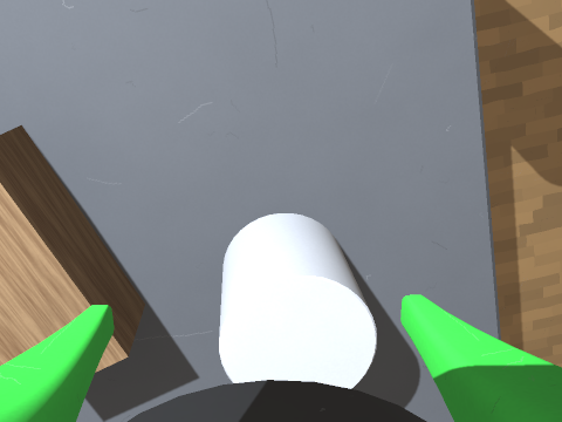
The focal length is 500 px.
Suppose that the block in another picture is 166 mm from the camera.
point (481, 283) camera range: 199 mm
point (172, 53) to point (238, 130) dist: 33 mm
